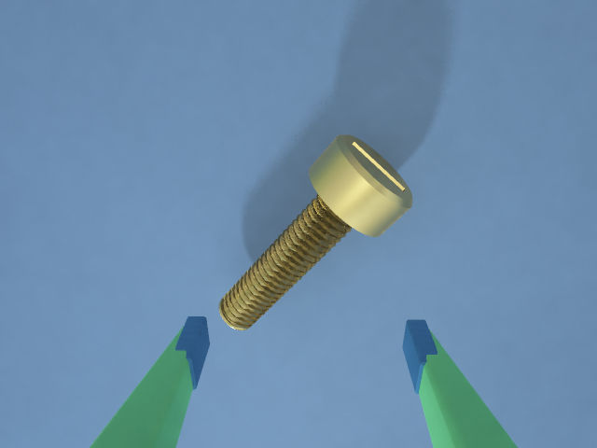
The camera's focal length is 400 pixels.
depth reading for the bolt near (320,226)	0.152 m
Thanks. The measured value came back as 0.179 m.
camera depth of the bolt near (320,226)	0.179 m
